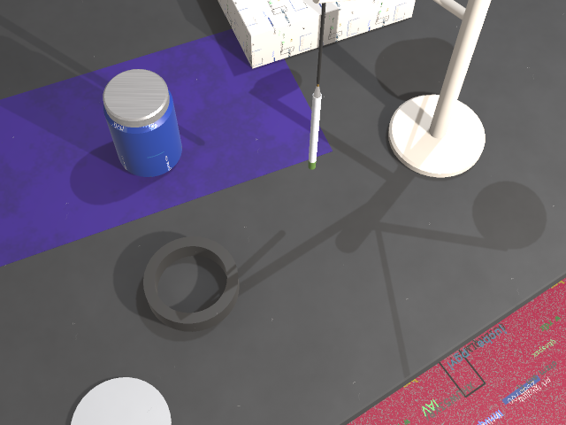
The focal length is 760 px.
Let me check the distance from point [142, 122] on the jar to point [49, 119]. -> Straight line: 191mm.
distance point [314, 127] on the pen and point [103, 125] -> My estimate is 317mm.
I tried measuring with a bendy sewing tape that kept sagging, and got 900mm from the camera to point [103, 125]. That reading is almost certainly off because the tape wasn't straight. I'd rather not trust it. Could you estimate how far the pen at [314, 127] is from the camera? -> 722mm.
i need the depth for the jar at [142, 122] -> Looks like 793mm.
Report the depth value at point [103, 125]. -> 921mm.
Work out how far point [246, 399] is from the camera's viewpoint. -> Approximately 764mm.
